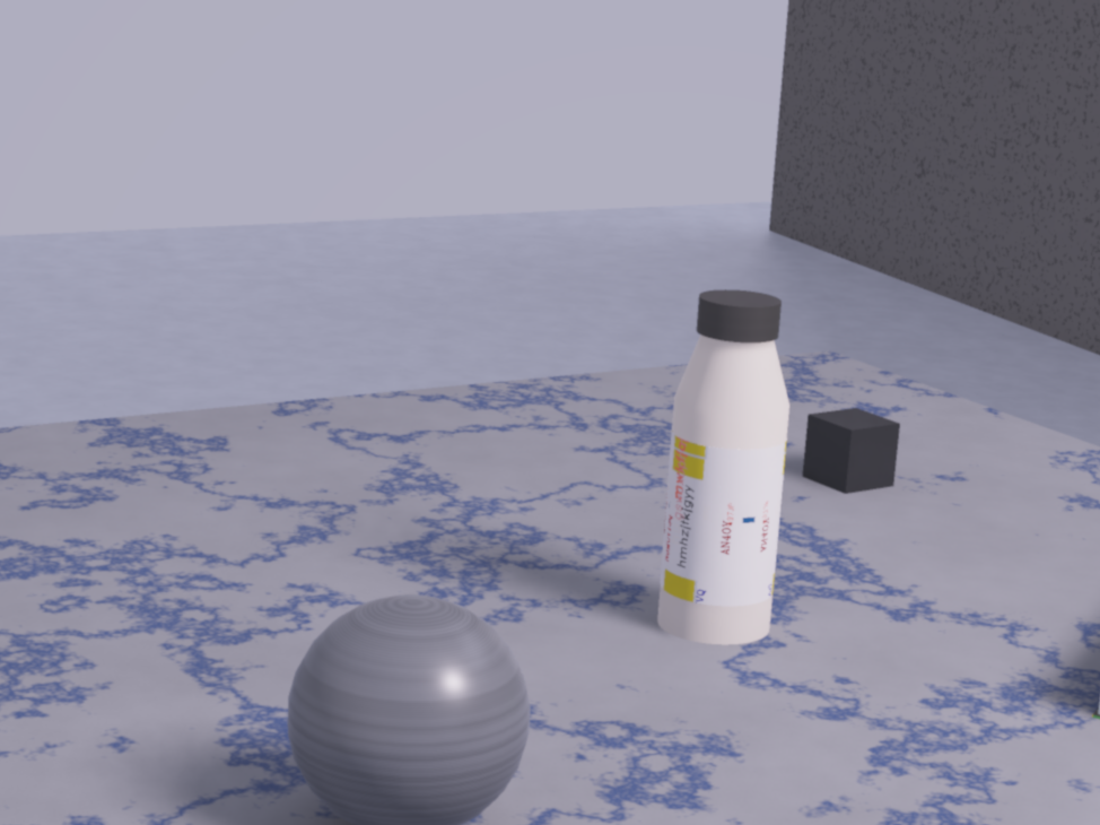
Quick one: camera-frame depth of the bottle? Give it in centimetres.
82.5 cm.
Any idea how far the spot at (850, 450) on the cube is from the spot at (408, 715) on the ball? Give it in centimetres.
I'd say 44.6 cm.
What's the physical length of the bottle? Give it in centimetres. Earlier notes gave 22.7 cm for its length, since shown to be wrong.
I'd say 13 cm.
